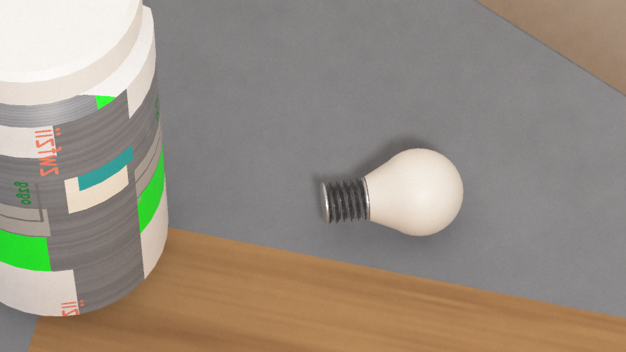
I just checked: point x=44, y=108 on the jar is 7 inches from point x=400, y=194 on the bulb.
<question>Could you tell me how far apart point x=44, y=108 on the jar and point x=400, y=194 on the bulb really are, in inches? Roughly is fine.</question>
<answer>7 inches</answer>
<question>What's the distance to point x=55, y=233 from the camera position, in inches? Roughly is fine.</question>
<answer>36 inches</answer>
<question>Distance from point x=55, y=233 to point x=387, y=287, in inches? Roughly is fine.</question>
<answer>6 inches</answer>
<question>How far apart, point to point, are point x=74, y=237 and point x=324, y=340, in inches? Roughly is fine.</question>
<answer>5 inches</answer>
